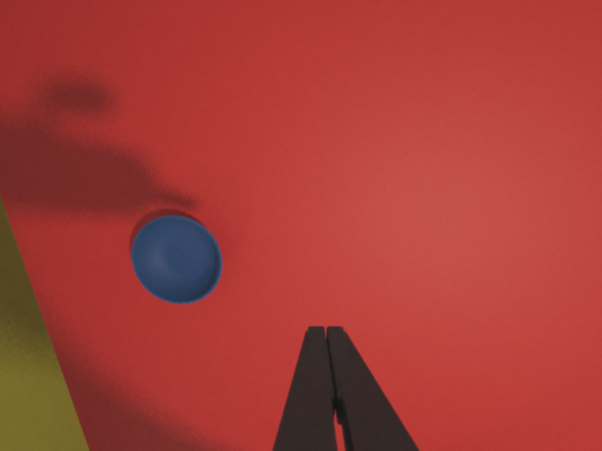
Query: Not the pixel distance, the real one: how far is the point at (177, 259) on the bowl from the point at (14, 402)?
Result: Looks like 59 cm.
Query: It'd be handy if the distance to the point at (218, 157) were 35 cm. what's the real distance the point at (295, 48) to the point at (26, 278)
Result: I get 77 cm.
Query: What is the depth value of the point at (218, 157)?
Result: Approximately 32 cm.
